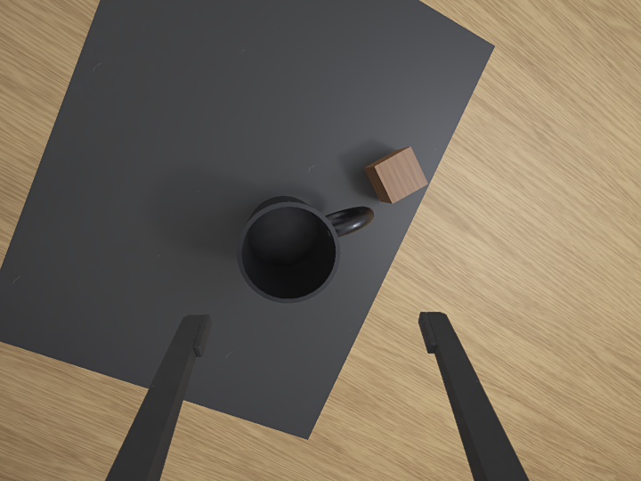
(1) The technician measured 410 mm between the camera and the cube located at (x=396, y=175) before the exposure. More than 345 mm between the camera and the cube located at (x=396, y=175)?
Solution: yes
